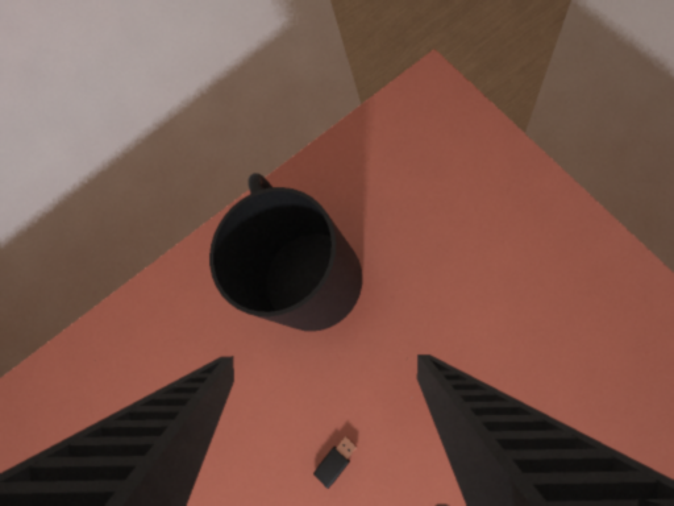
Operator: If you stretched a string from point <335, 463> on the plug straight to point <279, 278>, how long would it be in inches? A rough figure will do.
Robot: 6 inches.
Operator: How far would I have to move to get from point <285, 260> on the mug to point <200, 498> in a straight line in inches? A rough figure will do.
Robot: 8 inches.
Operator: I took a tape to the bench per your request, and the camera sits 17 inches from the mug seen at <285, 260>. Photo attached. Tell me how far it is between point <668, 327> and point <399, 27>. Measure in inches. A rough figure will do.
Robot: 48 inches.
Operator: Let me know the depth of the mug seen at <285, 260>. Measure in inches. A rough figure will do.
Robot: 17 inches.
